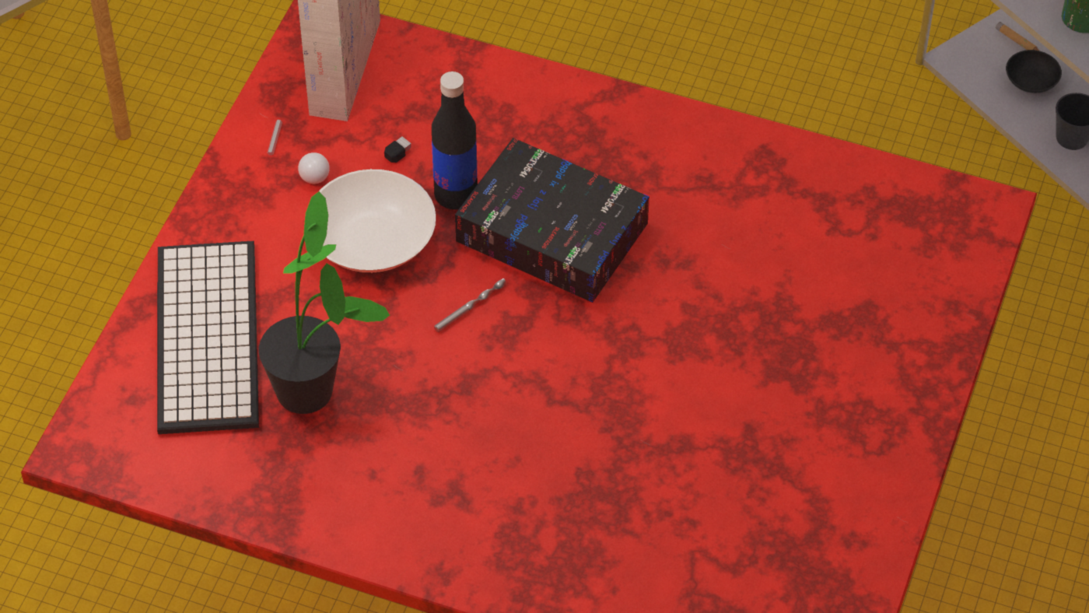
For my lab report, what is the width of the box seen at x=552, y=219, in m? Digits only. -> 0.22
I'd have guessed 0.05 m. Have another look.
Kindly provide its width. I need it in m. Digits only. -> 0.22
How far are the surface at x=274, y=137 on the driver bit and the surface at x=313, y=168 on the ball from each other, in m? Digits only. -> 0.11
